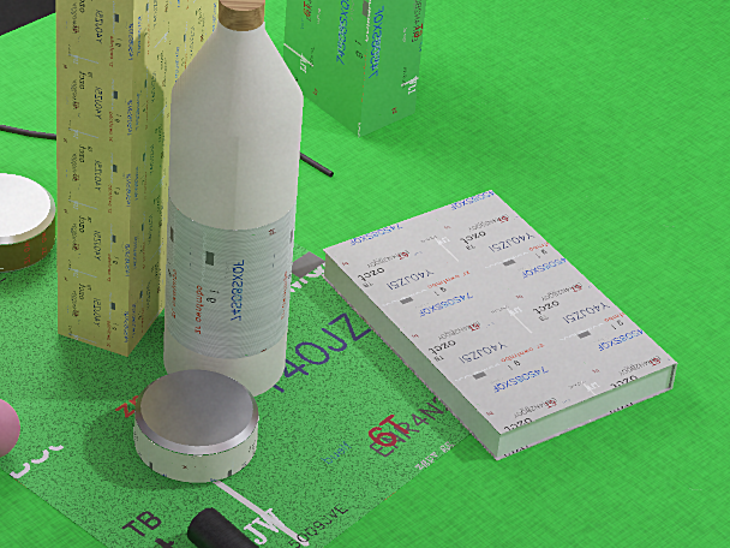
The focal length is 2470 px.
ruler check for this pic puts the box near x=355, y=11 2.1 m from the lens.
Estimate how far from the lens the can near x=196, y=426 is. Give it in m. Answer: 1.8
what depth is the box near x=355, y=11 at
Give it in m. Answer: 2.1
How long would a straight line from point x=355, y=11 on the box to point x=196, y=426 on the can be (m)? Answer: 0.5
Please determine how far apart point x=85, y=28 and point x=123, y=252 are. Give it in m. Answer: 0.2
